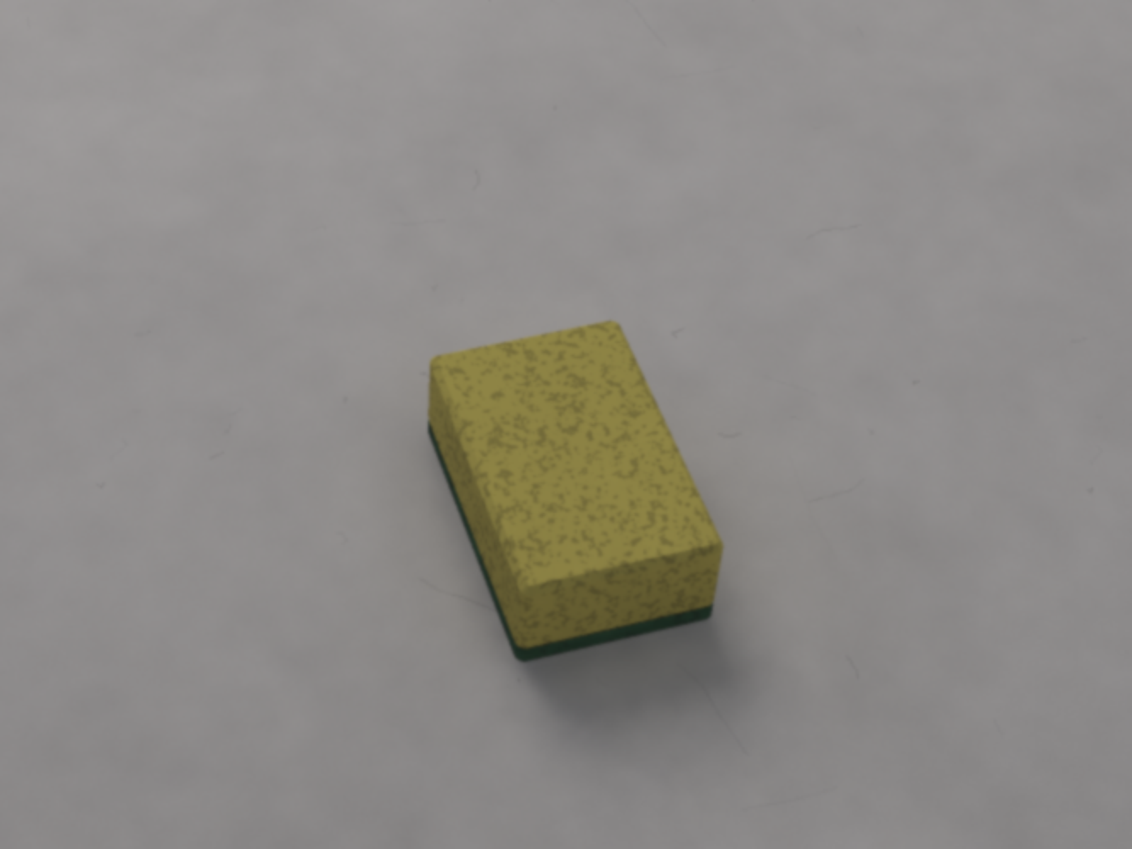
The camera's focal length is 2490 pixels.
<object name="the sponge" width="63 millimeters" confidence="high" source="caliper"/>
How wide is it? According to the information above, 63 millimeters.
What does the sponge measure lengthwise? 92 millimeters.
